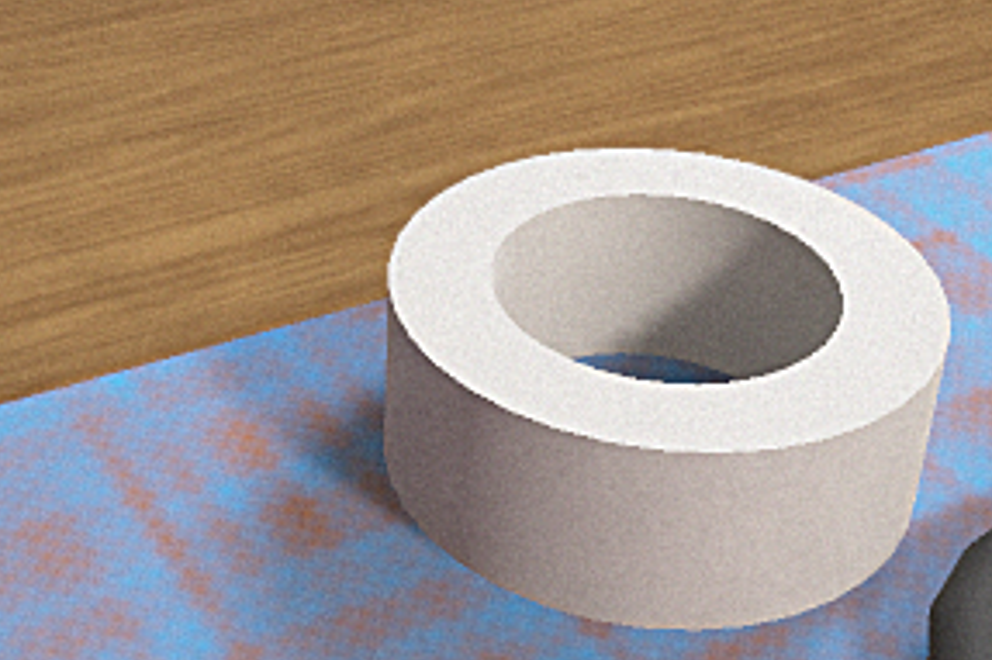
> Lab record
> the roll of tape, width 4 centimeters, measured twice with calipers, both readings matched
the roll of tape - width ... 4 centimeters.
